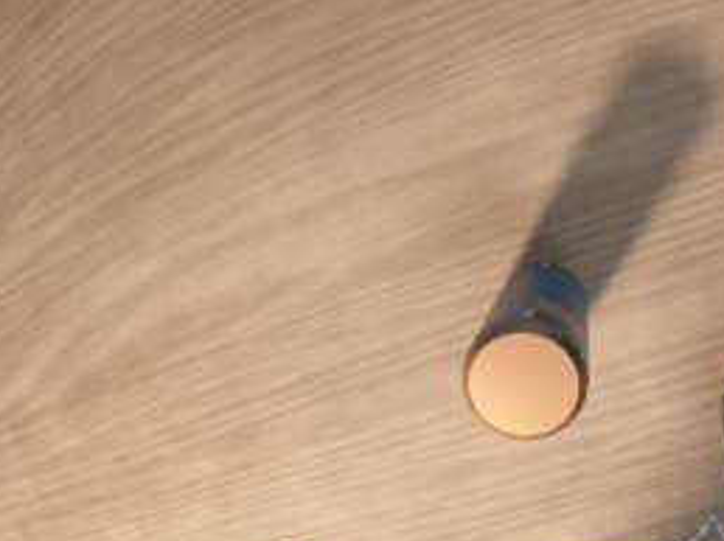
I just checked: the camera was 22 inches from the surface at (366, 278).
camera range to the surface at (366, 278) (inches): 22
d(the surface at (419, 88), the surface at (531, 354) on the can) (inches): 10
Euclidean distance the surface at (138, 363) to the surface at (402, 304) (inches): 12
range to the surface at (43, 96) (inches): 25
